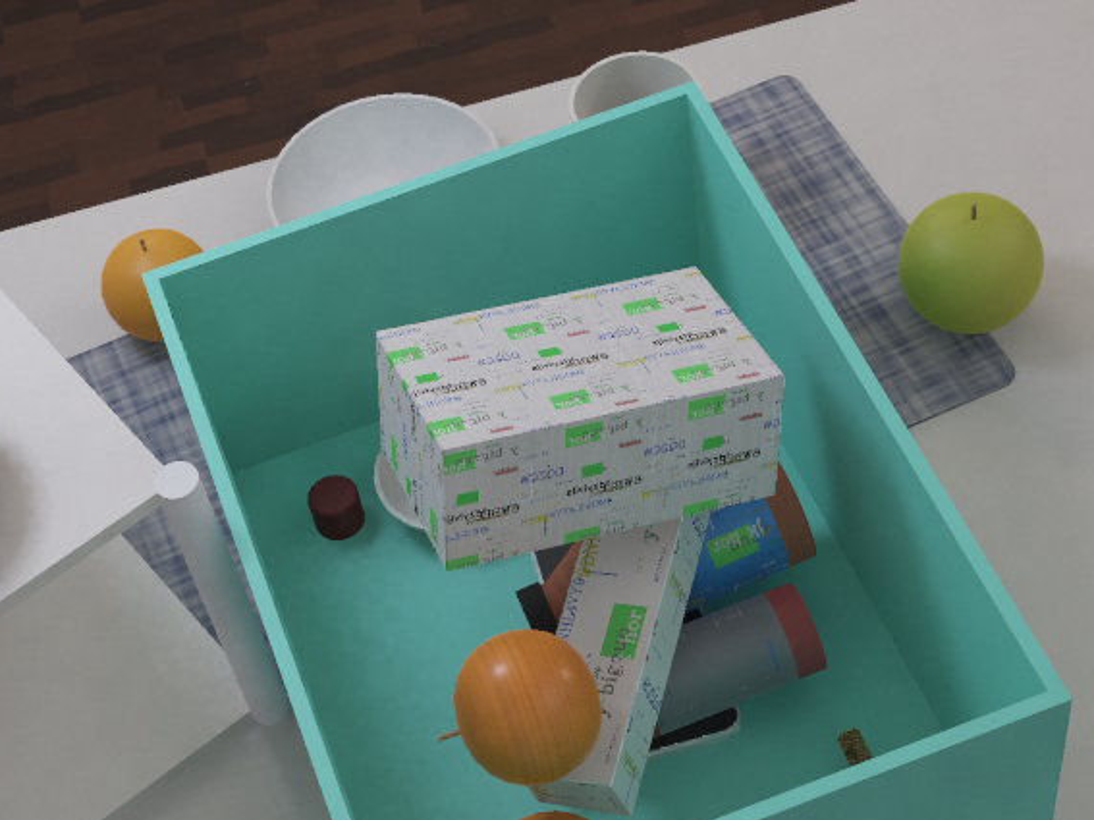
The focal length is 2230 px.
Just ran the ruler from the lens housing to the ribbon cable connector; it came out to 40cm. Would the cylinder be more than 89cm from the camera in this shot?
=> yes
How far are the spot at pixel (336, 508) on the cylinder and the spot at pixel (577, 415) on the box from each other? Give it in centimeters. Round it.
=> 25
